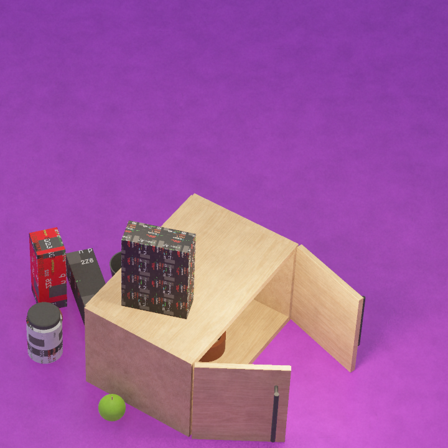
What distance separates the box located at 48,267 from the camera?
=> about 4.81m
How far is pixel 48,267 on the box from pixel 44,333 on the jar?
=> about 0.17m
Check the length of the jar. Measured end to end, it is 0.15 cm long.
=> I think there's been a mix-up: it looks like 0.15m, not 0.15 cm.
